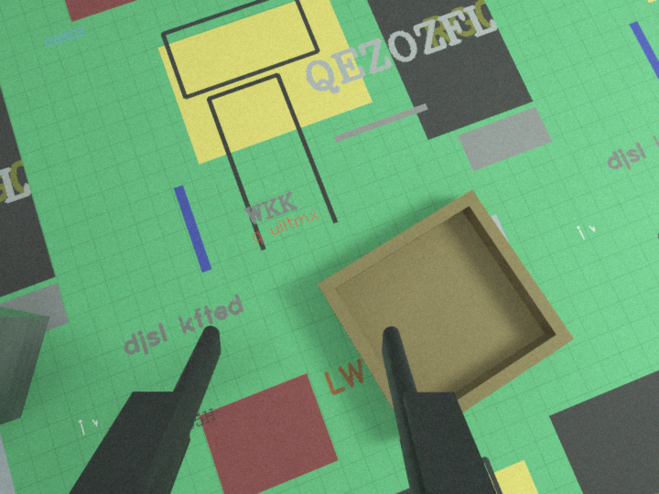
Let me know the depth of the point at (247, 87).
0.266 metres
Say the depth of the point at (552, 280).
0.25 metres
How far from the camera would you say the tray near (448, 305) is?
0.244 metres
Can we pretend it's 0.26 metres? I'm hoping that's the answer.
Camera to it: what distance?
0.244 metres
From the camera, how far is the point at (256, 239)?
0.252 metres
